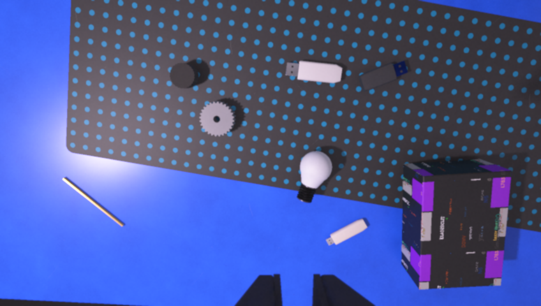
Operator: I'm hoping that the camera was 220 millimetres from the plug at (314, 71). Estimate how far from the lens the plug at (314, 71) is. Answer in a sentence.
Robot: Relative to the camera, the plug at (314, 71) sits at a depth of 303 millimetres.
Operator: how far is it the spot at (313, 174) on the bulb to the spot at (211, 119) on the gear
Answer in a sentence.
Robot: The 3D distance between the spot at (313, 174) on the bulb and the spot at (211, 119) on the gear comes to 113 millimetres.
